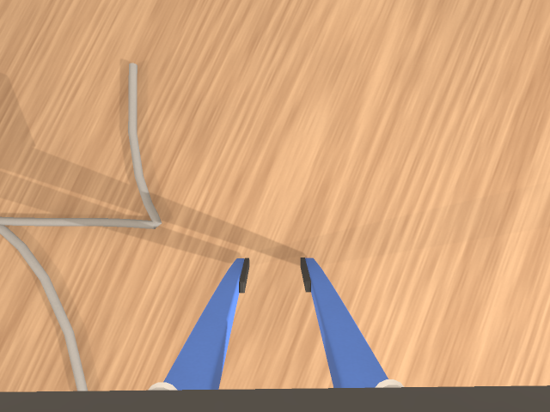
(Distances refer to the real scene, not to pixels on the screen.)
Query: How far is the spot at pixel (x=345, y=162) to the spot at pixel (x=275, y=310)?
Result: 7.2 centimeters.
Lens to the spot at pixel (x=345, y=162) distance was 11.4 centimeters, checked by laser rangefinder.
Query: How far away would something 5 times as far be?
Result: 57 centimeters.
